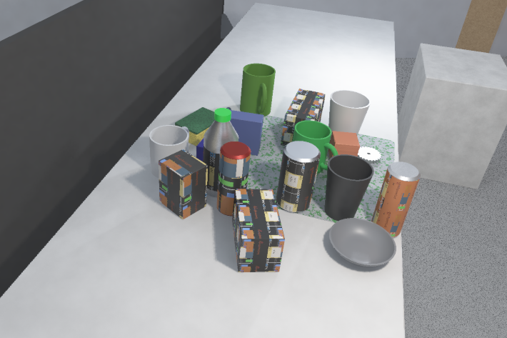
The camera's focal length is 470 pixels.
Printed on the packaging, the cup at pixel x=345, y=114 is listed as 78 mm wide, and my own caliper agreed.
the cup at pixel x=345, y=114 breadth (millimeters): 78
